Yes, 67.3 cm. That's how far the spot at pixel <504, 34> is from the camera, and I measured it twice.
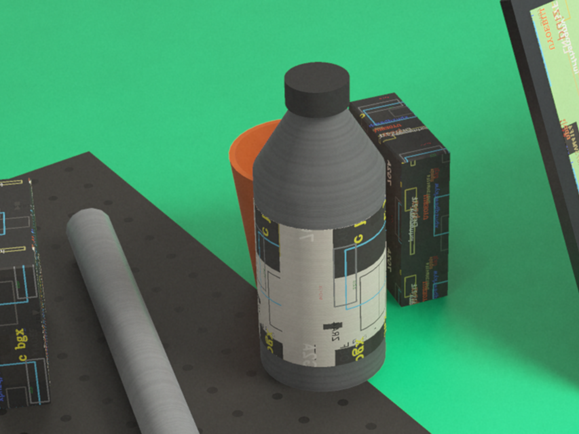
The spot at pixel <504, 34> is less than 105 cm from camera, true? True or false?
True.
